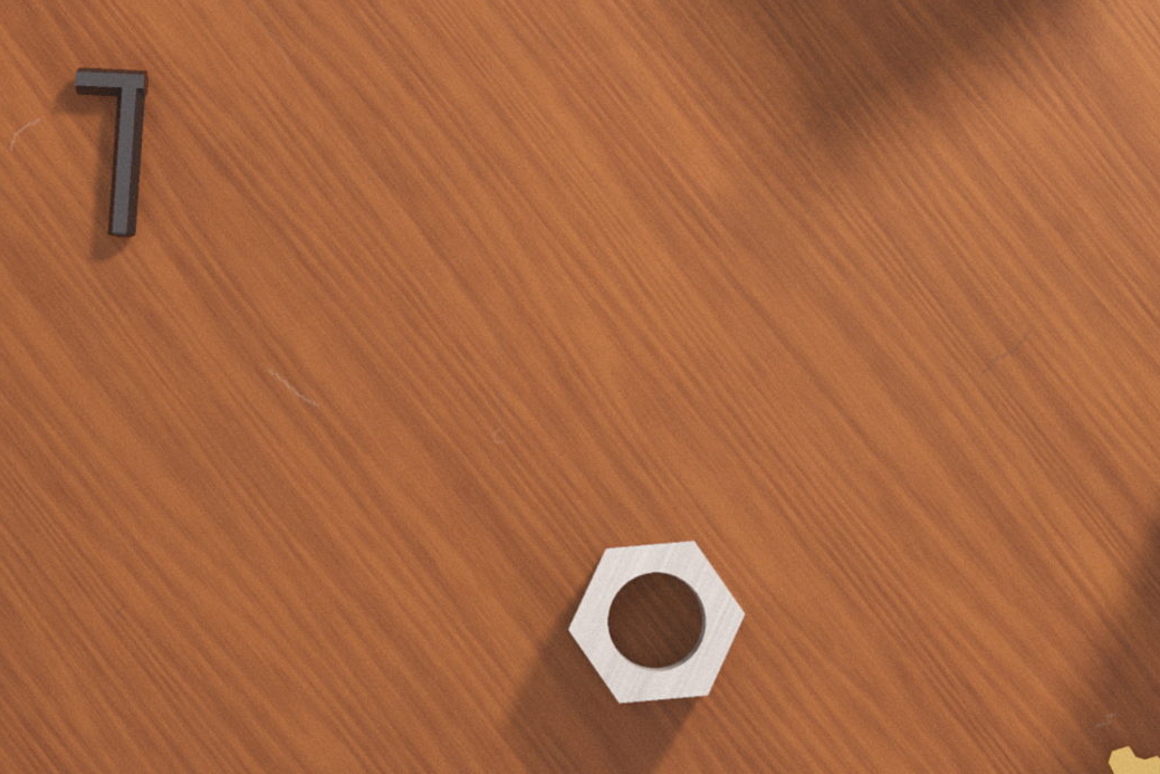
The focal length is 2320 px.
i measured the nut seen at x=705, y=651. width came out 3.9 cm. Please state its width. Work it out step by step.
Actual size ~ 3.9 cm (as stated)
No estimate is needed, so the answer is 3.9 cm.
